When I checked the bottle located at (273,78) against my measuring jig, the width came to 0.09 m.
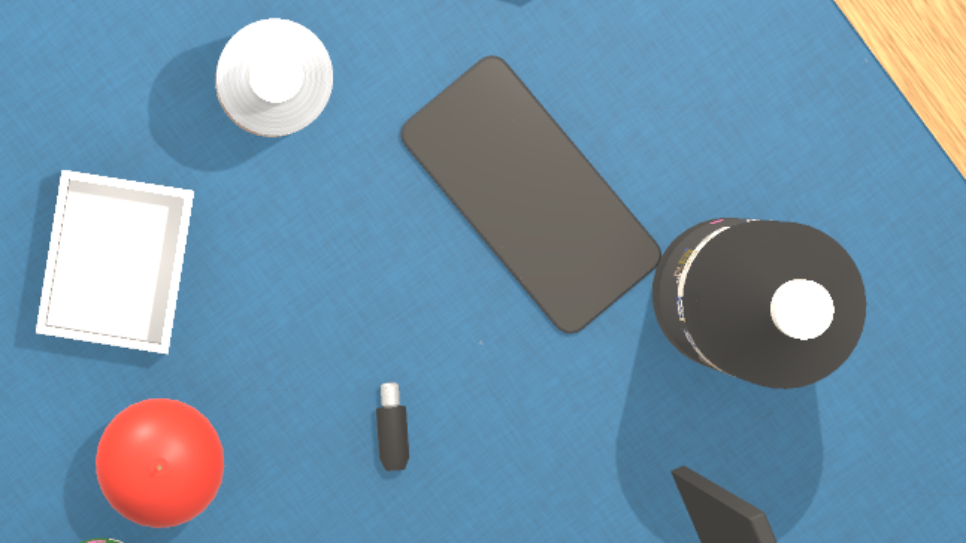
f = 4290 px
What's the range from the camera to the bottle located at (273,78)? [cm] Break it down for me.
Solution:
Real span ≈ 9.0 cm (from the question)
Opposite edges: (215, 78), (332, 78)
Apparent span = 332 − 215 = 117 px
Distance = focal length × real span ÷ apparent span = 4290 × 9.0 ÷ 117 = 330.0 cm
